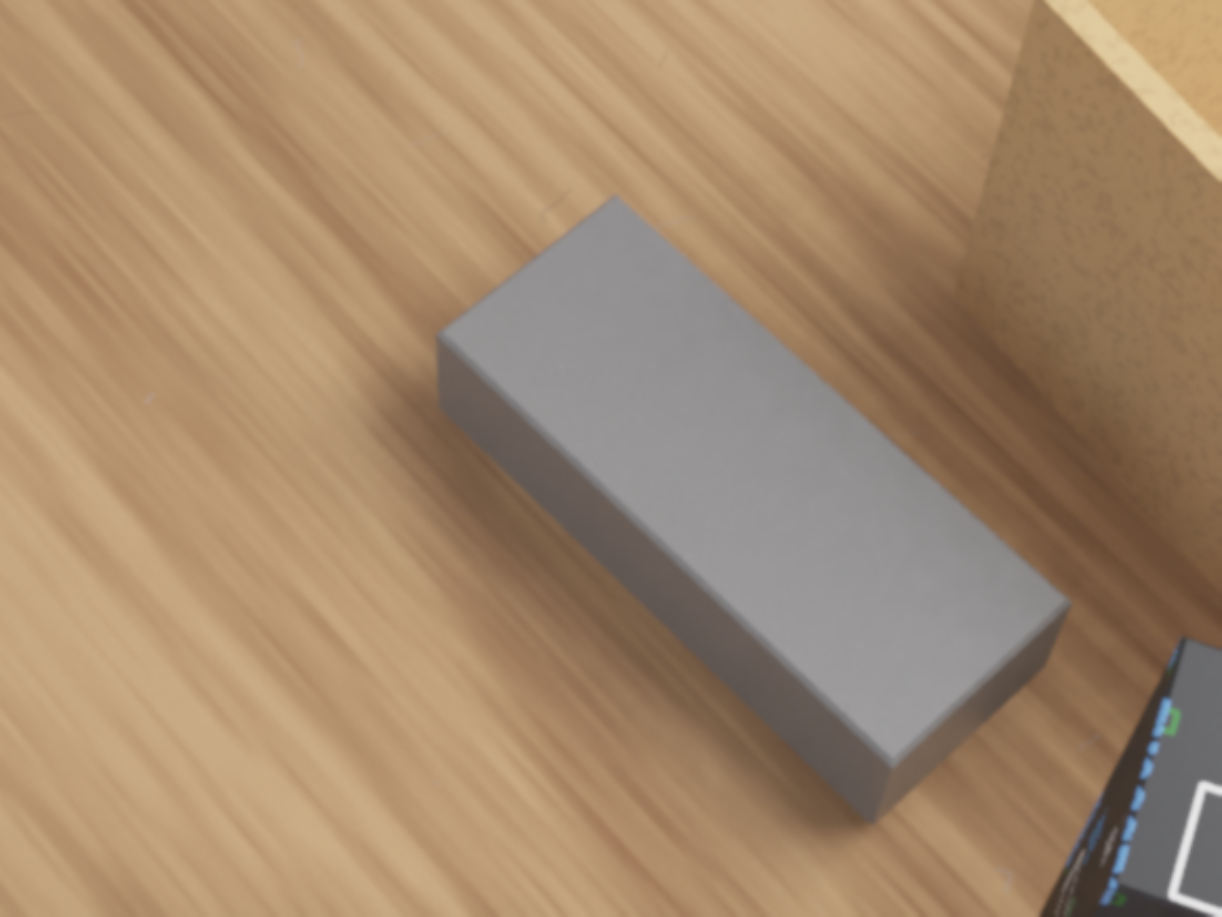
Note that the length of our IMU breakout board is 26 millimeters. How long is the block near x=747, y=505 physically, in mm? Estimated 145 millimeters.
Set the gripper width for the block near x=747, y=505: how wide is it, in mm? 64 millimeters wide.
